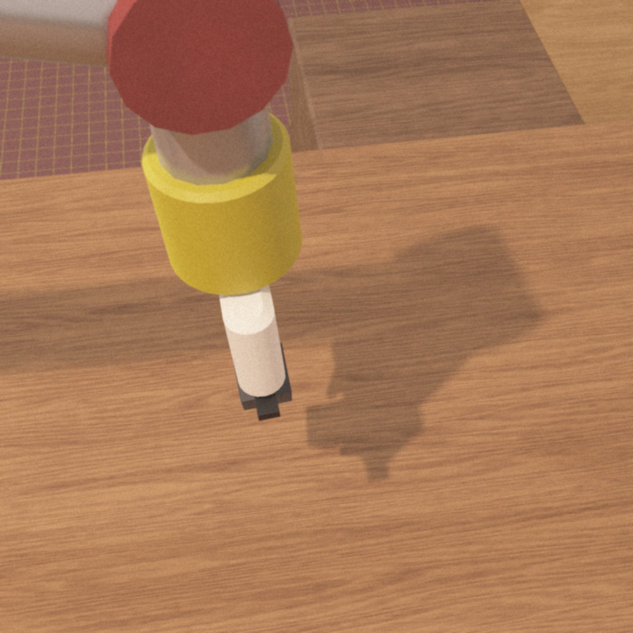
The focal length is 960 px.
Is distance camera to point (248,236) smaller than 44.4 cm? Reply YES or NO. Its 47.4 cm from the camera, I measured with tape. NO
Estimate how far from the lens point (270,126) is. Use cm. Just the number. 46.2
